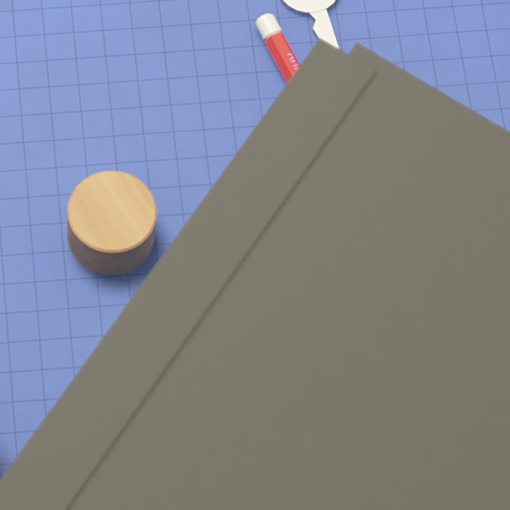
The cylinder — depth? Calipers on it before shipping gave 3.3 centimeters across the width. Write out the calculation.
Real size ≈ 3.3 cm (from the question)
Endpoints: (67, 221), (155, 224)
Apparent size = √((155 - 67)² + (224 - 221)²) = 88 px
Focal length ≈ 2000 px
Distance = focal length × real size / apparent size = 2000 × 3.3 / 88 = 75.0 cm
